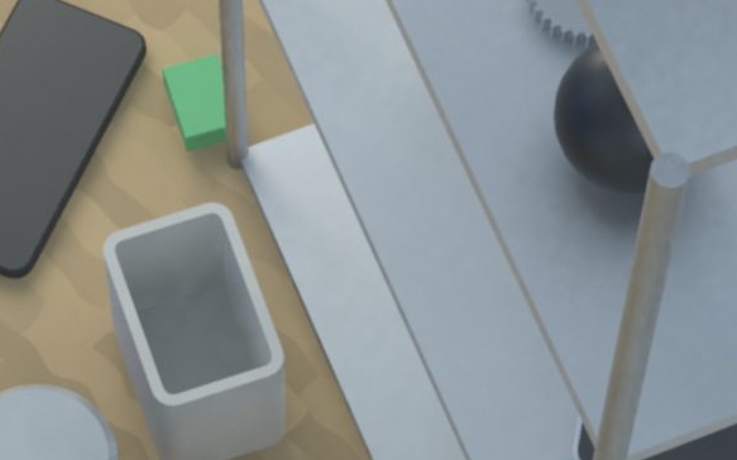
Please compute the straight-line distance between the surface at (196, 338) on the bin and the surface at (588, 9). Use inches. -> 28.6
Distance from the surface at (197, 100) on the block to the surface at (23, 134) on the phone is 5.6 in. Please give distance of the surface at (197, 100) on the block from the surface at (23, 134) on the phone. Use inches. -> 5.6
